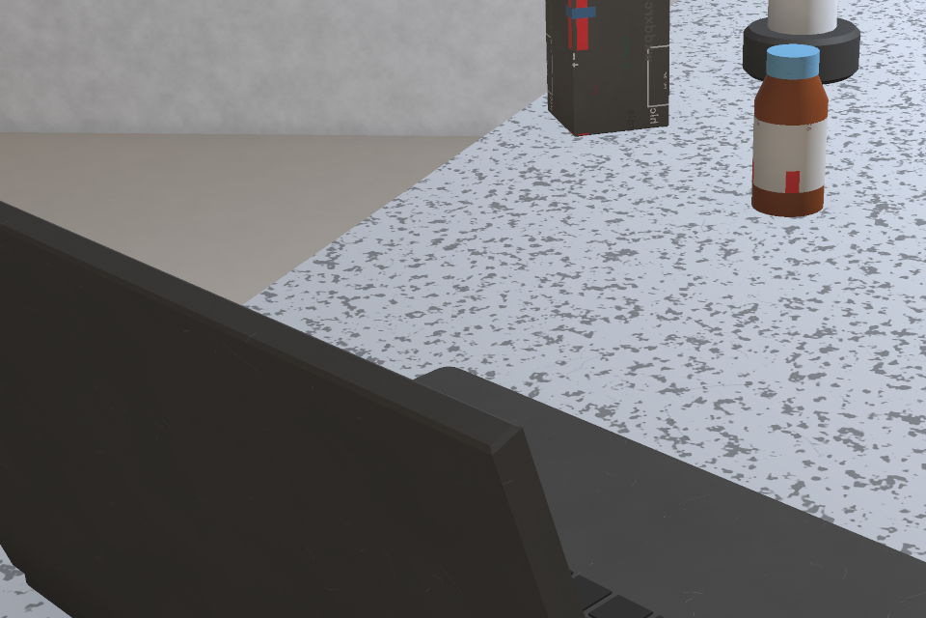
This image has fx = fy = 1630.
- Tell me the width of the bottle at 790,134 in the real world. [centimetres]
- 4.3 centimeters.
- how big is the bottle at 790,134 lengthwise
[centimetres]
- 10 centimeters.
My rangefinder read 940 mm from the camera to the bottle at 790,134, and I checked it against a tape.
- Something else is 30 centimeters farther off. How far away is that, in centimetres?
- 124 centimeters.
